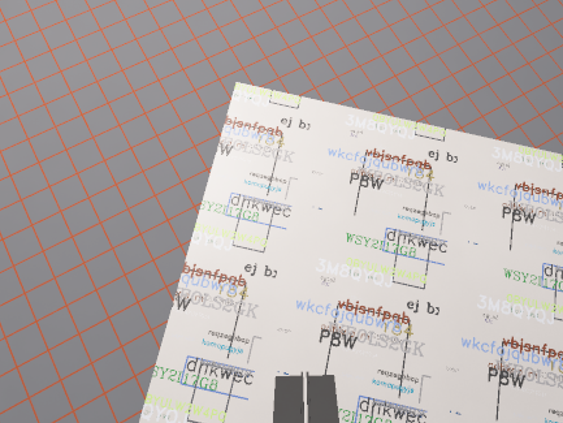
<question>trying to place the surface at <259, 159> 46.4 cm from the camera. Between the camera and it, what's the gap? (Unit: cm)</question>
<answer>29.7</answer>
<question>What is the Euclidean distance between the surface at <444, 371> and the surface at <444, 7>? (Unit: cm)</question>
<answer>21.9</answer>
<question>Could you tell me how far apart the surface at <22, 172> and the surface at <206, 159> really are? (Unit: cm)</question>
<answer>9.8</answer>
